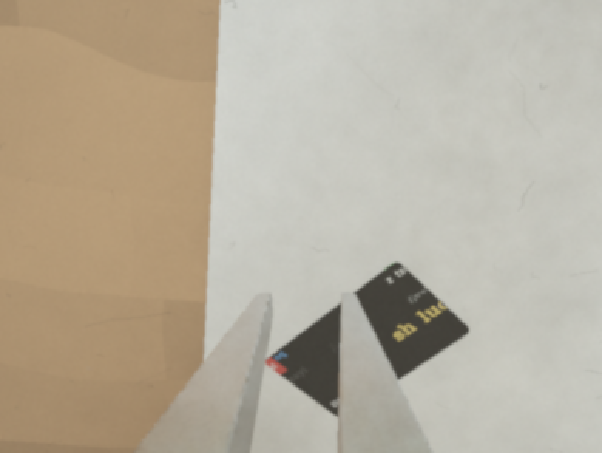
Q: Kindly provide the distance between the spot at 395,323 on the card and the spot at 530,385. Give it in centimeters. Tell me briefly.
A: 8 centimetres
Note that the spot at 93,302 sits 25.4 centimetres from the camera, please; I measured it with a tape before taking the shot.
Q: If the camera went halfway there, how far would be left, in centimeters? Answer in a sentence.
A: That comes to 12.7 centimetres.
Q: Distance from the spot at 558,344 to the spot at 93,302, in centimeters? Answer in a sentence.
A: It comes to 21.9 centimetres.
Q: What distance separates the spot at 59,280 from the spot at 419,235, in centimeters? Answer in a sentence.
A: I get 16.2 centimetres.
